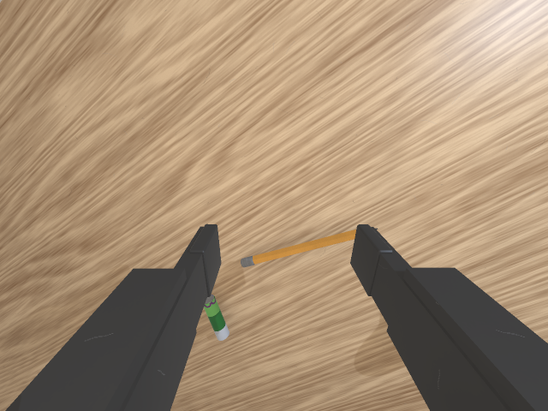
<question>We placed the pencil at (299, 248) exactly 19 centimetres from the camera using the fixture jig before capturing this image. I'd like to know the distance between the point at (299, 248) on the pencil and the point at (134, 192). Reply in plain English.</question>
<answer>It comes to 16.3 centimetres.</answer>
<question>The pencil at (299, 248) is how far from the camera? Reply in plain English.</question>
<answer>The depth is 19 centimetres.</answer>
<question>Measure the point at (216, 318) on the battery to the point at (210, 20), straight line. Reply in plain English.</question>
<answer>26.1 centimetres</answer>
